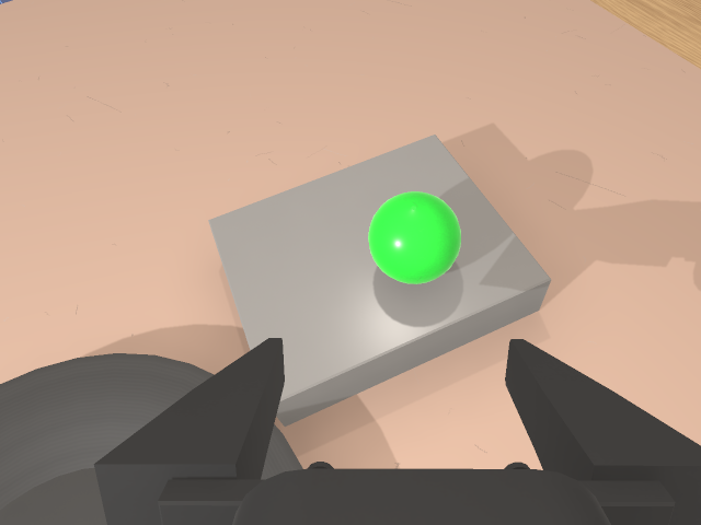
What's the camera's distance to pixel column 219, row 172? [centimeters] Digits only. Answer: 32.3
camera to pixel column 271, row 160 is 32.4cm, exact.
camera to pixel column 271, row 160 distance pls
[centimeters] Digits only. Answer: 32.4
